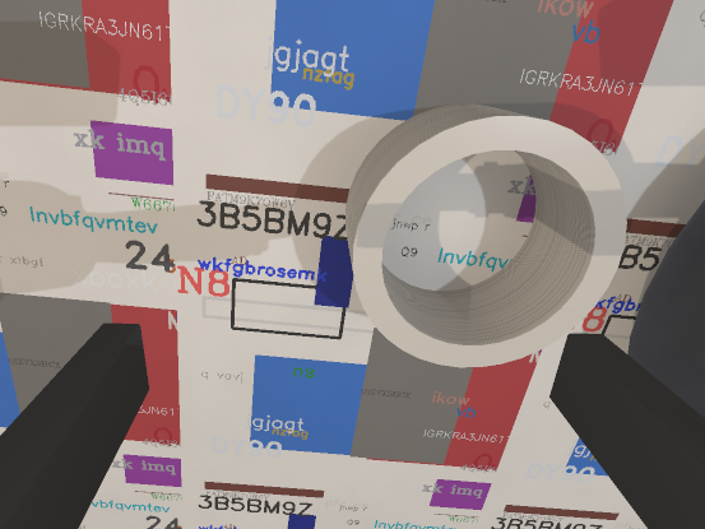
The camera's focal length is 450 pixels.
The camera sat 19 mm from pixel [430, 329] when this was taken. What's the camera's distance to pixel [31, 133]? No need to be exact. It's about 18 centimetres away.
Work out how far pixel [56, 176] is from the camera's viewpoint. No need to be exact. Maybe 19 centimetres.
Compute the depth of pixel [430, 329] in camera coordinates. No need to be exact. 19 mm can't be right. It looks like about 19 centimetres.
